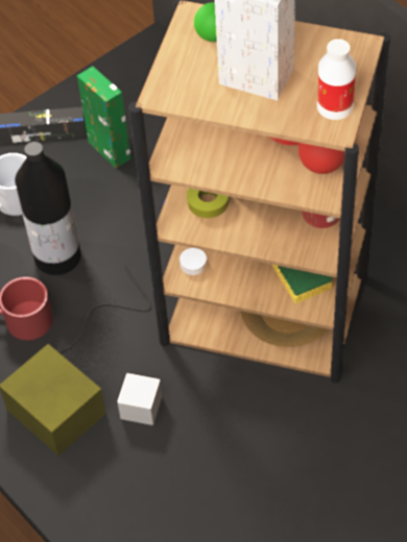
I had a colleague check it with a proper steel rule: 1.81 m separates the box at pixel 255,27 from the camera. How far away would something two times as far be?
3.62 m
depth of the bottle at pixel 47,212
around 2.36 m
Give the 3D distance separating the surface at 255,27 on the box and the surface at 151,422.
around 0.8 m
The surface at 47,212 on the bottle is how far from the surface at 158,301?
around 0.26 m
